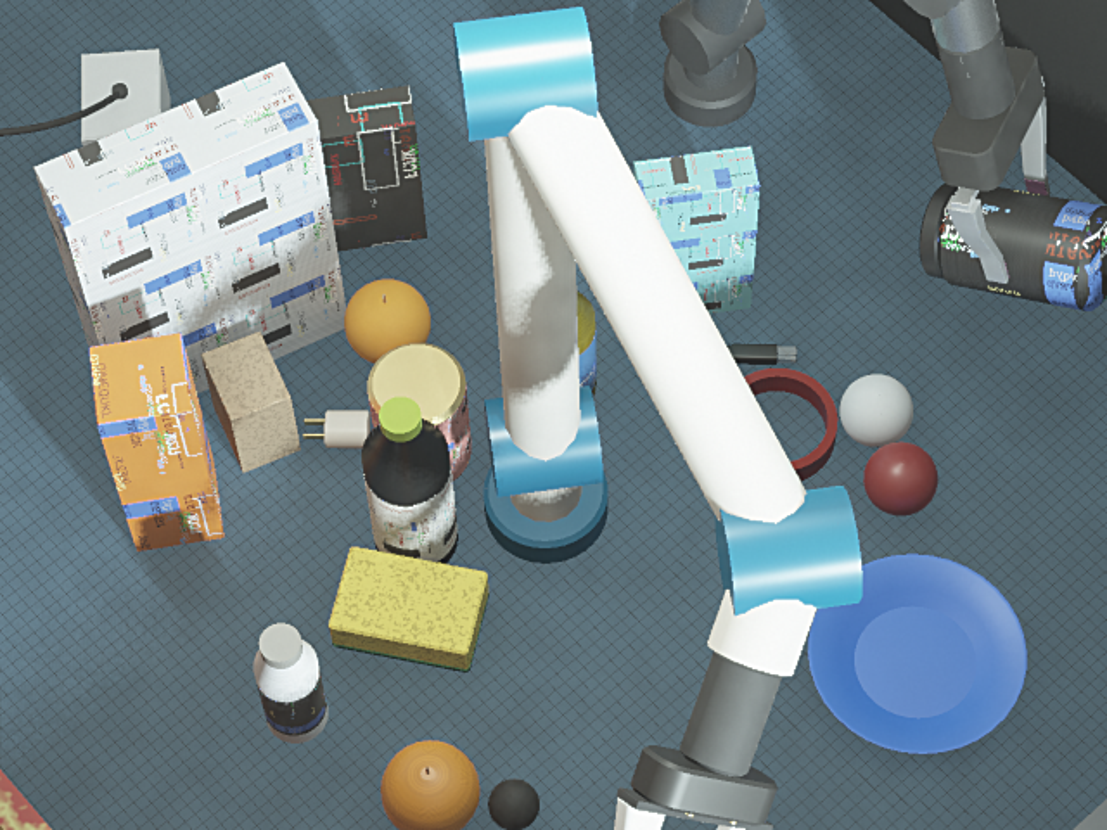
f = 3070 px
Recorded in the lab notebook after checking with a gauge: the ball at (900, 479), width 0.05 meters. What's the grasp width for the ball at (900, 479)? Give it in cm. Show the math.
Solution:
Actual size = 5.0 cm (as stated)
Answer: 5.0 cm
